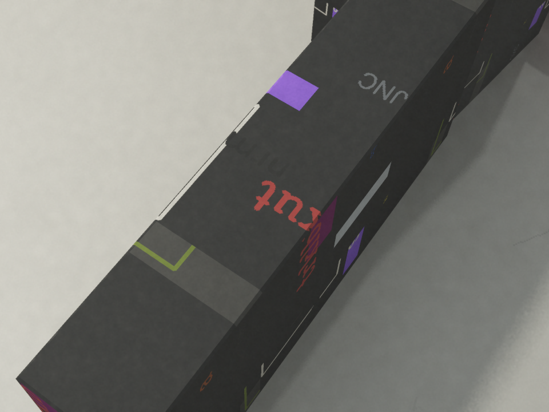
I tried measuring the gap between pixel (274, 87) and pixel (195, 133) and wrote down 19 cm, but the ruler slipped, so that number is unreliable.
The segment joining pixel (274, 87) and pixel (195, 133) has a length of 11 cm.
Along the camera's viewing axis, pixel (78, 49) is 37 cm out.
